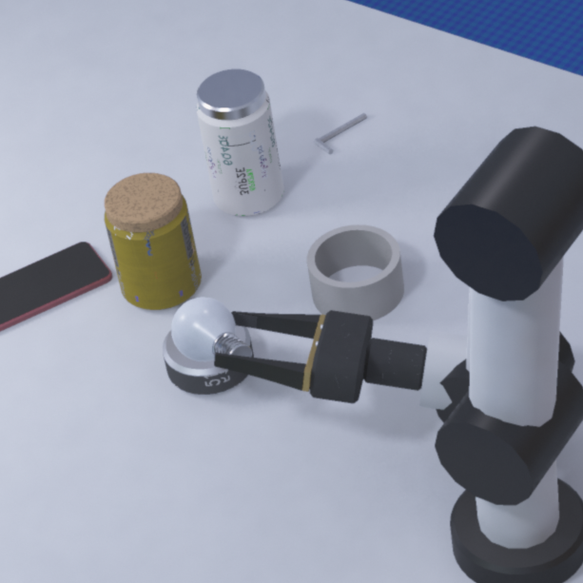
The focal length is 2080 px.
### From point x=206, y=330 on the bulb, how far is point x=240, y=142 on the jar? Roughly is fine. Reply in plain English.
0.3 meters

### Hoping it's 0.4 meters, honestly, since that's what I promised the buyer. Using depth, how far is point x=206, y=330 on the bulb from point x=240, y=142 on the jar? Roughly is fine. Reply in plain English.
~0.3 meters

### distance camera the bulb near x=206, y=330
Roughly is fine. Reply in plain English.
Approximately 1.8 meters.

